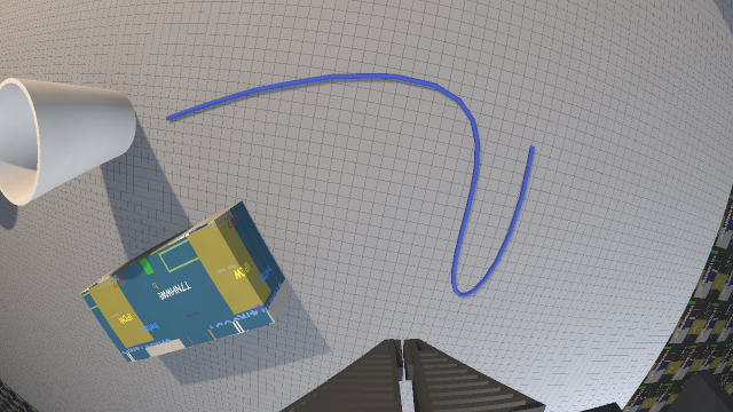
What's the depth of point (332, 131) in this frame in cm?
22.8 cm
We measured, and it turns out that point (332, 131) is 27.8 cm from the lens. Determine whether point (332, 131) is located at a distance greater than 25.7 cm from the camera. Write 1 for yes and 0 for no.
1
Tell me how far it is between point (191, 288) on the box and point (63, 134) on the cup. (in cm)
16.5 cm
